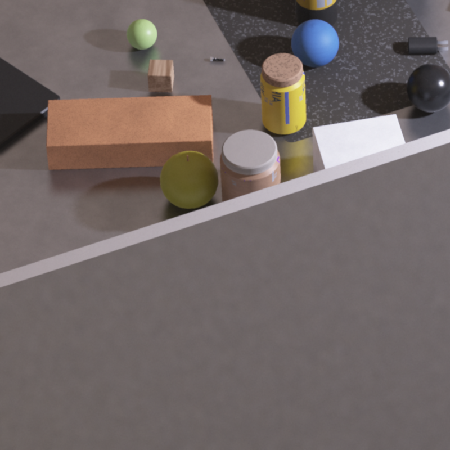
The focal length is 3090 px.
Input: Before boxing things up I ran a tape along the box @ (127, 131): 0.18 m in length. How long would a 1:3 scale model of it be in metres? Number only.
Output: 0.06
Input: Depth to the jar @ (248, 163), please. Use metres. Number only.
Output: 3.26
